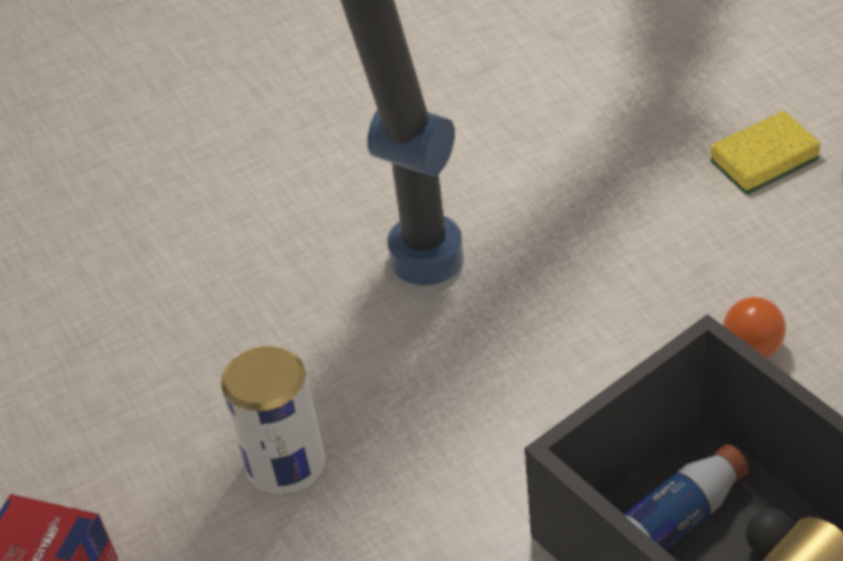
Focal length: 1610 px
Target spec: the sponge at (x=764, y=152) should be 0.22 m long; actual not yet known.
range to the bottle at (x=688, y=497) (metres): 1.29
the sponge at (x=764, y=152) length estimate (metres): 0.1
